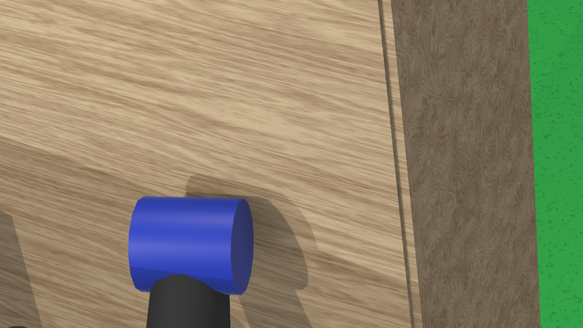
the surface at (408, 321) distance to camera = 130.9 centimeters
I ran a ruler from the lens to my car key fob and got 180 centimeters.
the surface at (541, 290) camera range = 276.6 centimeters
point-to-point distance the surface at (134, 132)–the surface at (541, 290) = 152.6 centimeters
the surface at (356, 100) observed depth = 120 centimeters
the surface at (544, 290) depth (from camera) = 276.5 centimeters
